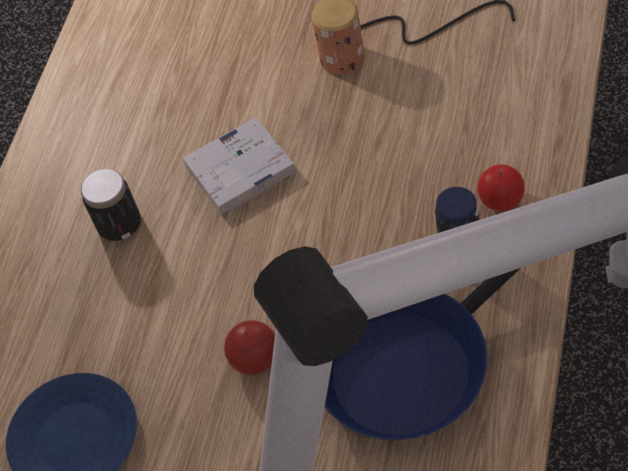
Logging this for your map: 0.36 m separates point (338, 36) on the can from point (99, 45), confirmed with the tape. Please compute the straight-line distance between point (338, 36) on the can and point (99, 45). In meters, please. 0.36 m.
